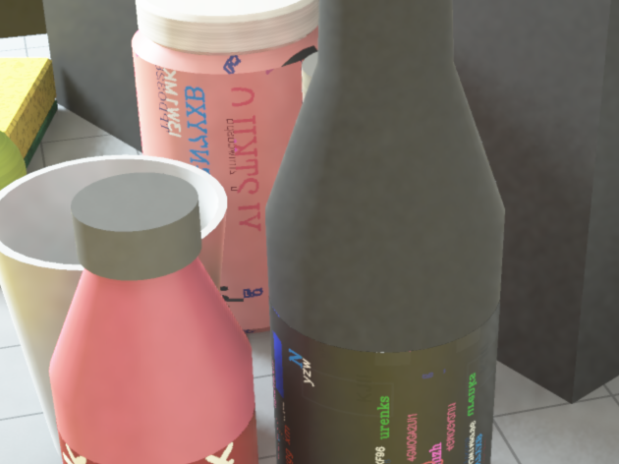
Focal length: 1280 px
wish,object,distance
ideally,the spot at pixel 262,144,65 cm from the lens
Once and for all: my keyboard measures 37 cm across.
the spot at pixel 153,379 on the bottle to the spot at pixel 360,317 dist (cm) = 5.1
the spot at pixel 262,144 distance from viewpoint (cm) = 47.7
